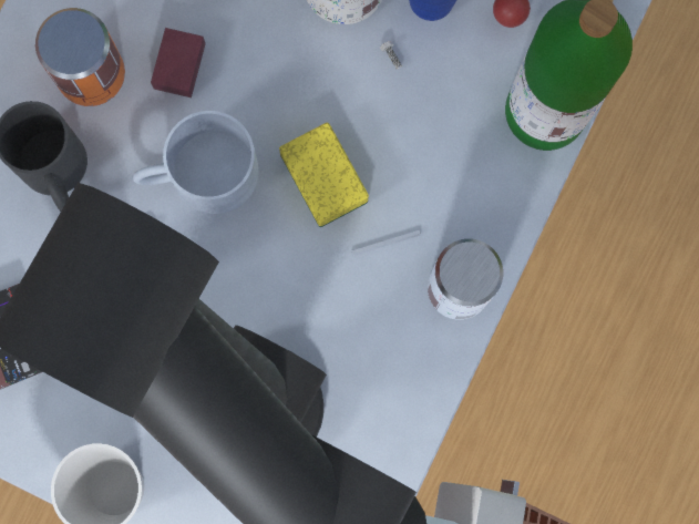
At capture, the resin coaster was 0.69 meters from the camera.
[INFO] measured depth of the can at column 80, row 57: 1.38 meters
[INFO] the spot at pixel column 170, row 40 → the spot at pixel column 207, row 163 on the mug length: 0.14 meters
